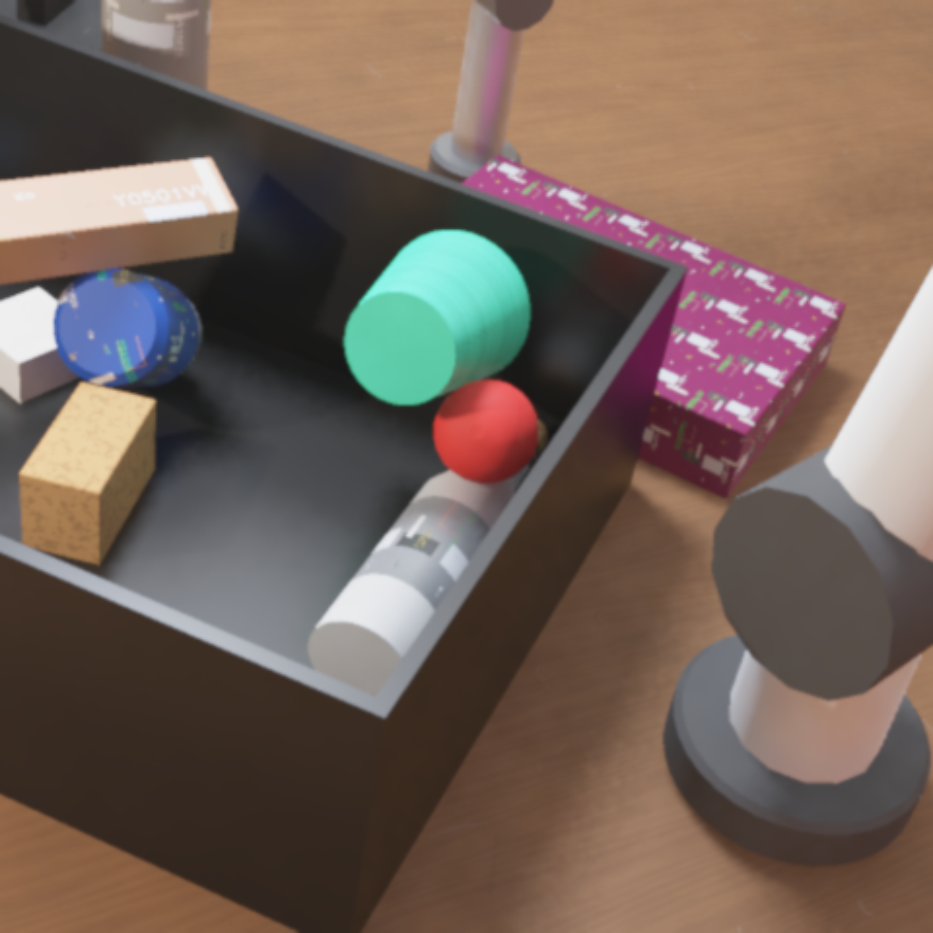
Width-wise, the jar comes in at 0.09 m.
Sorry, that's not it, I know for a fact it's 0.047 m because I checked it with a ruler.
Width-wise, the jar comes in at 0.047 m.
